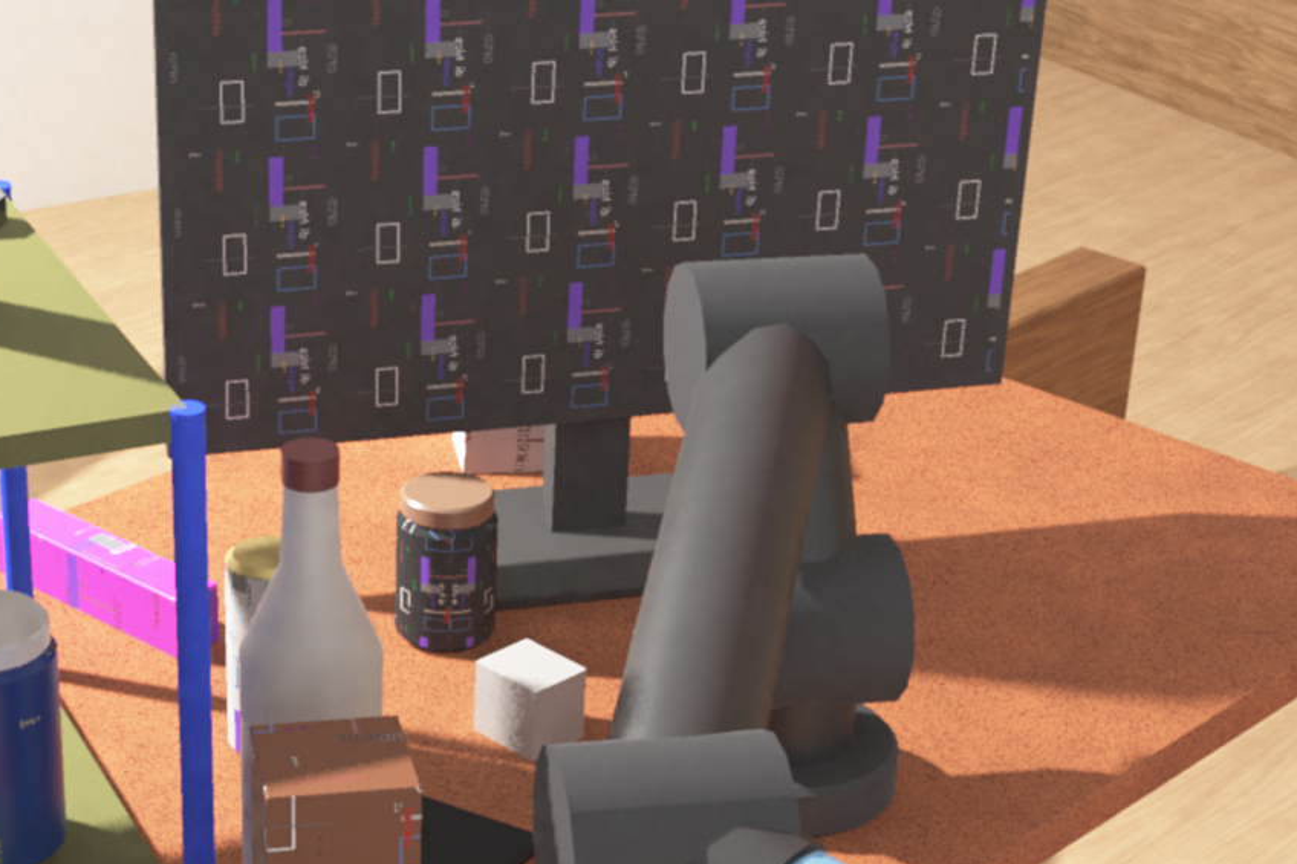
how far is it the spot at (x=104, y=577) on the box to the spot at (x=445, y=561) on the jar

roughly 0.23 meters

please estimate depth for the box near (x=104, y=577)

roughly 1.9 meters

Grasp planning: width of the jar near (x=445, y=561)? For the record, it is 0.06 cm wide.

I think there's been a mix-up: it looks like 0.06 meters, not 0.06 cm.

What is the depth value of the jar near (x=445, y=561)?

roughly 1.84 meters

